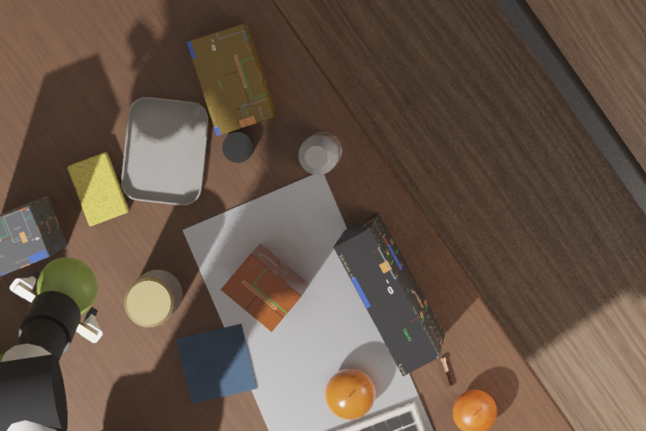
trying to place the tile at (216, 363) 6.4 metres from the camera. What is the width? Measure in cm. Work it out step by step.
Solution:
Depth ≈ 488.2 cm
Edge pixels: (184, 371), (248, 356)
Apparent span = √((248 - 184)² + (371 - 356)²) = 66 px
Focal length ≈ 3620 px
Actual span = depth · apparent span / focal length = 488.2 · 66 / 3620 = 8.9 cm
